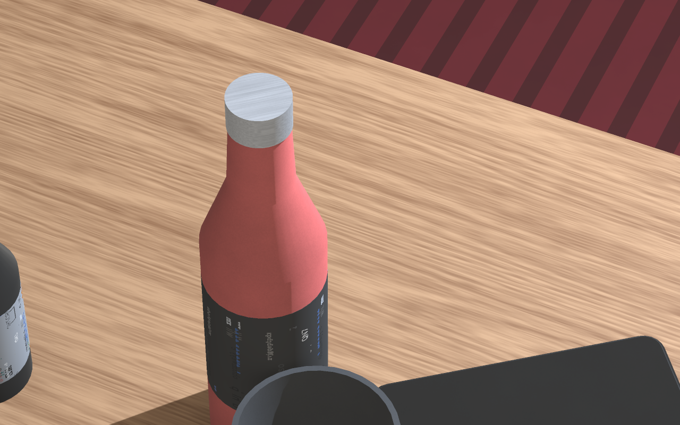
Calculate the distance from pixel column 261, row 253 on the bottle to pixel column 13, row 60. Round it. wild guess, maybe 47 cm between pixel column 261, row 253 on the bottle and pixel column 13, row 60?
36 cm

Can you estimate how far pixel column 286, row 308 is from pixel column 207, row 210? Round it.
21 cm

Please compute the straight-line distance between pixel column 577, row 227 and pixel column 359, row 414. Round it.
22 cm

